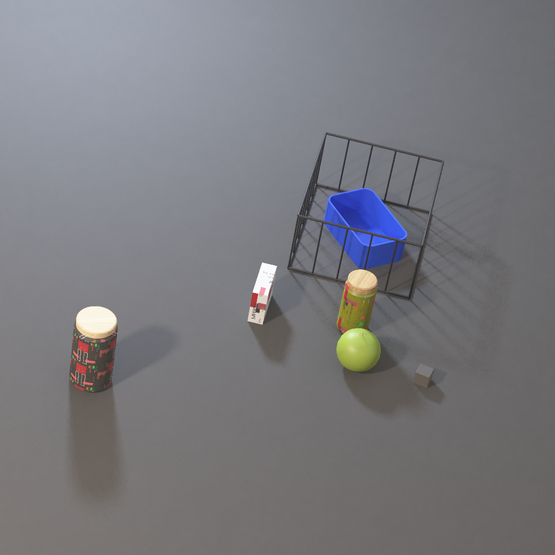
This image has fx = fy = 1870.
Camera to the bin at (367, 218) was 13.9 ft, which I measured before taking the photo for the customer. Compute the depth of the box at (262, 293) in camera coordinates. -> roughly 12.7 ft
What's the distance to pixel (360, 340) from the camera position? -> roughly 12.5 ft
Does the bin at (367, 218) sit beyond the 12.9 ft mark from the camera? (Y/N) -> Y
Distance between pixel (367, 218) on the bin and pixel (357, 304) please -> roughly 1.4 ft
